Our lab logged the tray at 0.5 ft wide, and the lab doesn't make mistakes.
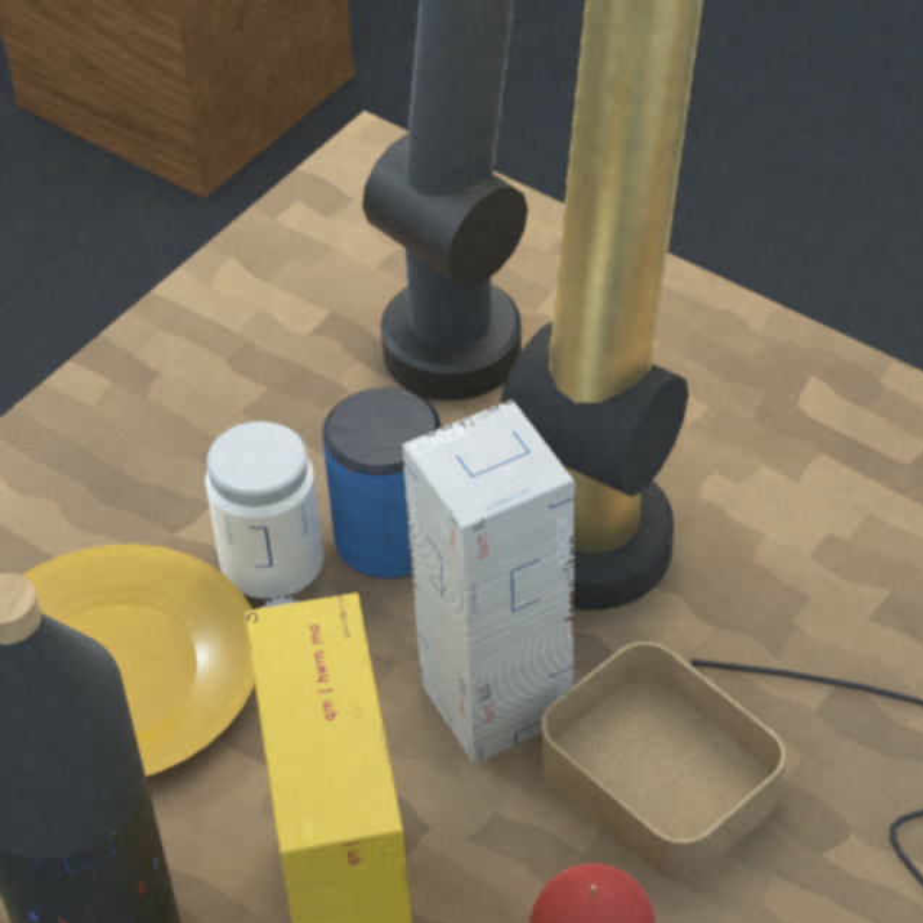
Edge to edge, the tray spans 0.5 ft.
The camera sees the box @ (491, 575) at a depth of 4.5 ft.
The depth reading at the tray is 5 ft.
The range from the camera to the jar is 5 ft.
